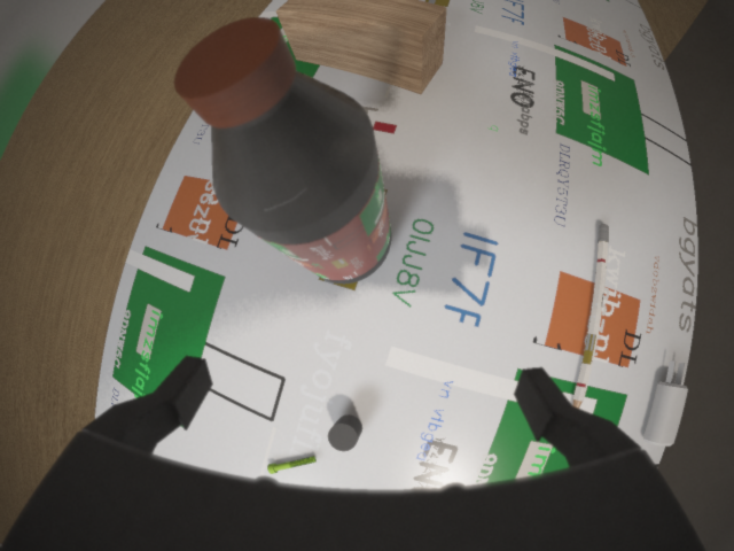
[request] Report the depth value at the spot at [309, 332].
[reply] 21 centimetres
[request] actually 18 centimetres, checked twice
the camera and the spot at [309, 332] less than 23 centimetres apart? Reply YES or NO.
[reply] YES
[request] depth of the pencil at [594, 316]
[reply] 15 centimetres
